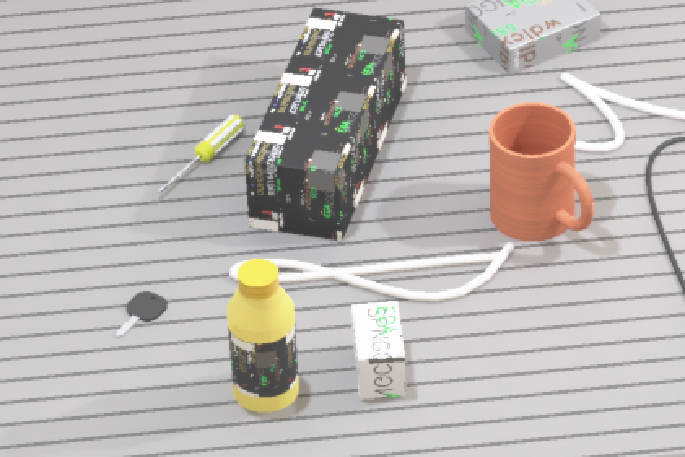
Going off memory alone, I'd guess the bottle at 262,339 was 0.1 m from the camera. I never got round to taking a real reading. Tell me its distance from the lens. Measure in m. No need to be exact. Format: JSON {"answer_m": 2.5}
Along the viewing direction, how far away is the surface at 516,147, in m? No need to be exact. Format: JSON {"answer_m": 2.7}
